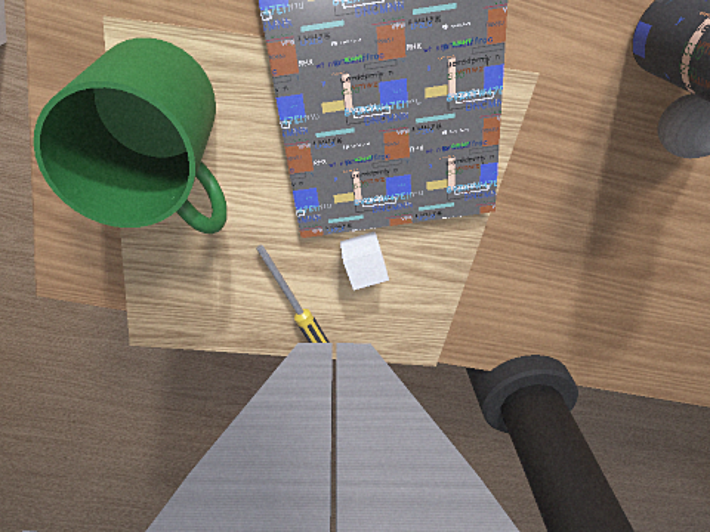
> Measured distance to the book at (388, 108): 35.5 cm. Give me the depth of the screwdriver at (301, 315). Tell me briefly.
44.3 cm.
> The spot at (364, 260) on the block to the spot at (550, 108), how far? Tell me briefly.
I get 16.5 cm.
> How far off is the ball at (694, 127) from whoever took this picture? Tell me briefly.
The camera is 35.7 cm from the ball at (694, 127).
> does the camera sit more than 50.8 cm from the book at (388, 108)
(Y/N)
N
